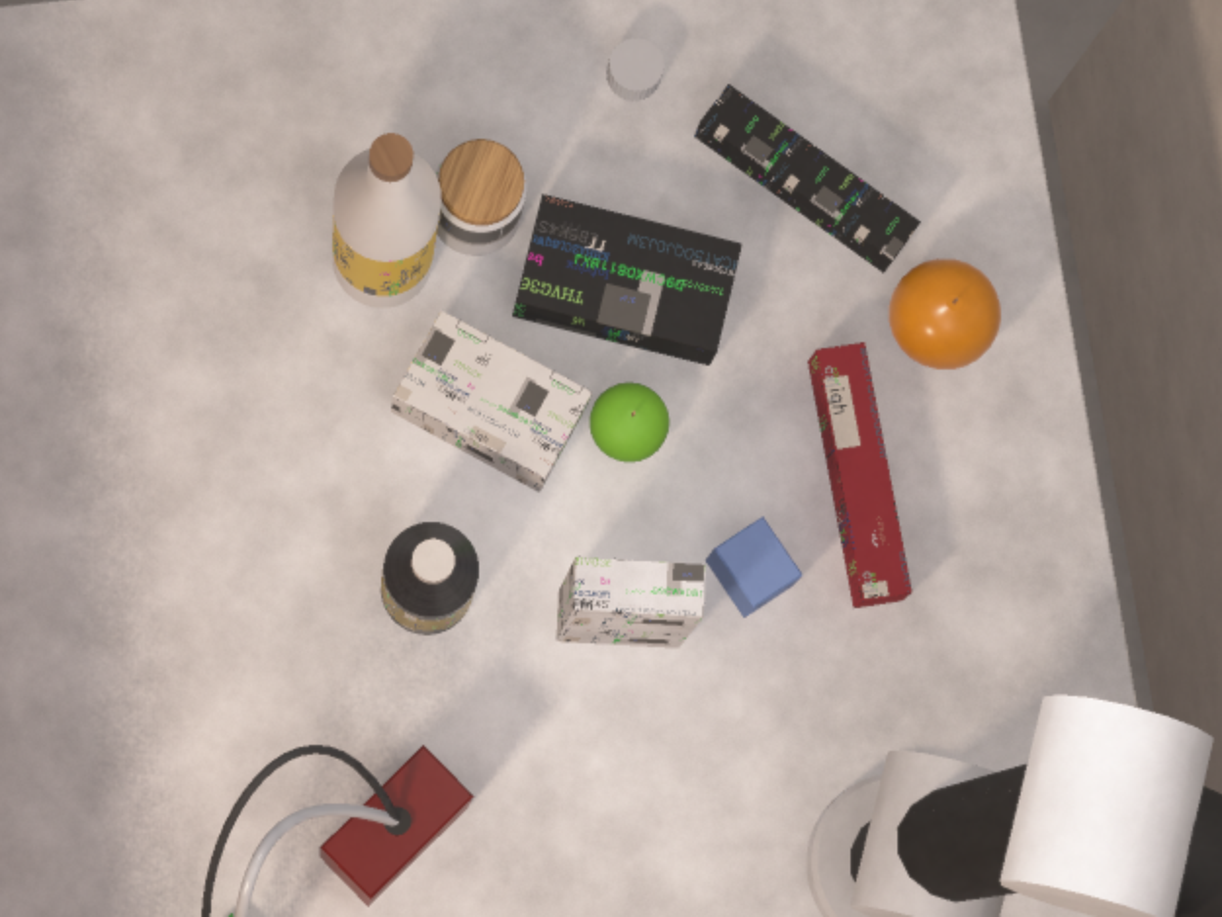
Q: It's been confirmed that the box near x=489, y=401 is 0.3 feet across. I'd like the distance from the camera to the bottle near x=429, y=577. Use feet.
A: 8.7 feet
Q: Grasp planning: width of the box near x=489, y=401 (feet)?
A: 0.3 feet
